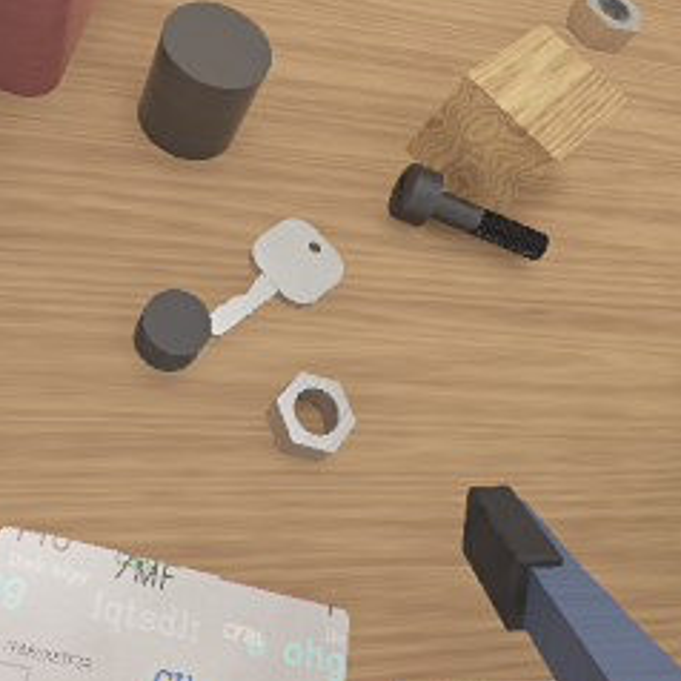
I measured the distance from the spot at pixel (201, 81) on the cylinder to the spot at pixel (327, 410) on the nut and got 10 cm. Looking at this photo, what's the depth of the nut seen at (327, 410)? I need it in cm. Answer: 21.7 centimeters from the camera.
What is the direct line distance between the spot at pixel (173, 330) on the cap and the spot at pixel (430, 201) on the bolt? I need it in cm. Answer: Straight line: 10 centimeters.
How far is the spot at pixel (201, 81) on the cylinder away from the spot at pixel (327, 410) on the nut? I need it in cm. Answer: According to the information above, 10 centimeters.
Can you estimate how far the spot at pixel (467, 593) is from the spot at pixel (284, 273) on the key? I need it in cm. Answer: It comes to 10 centimeters.
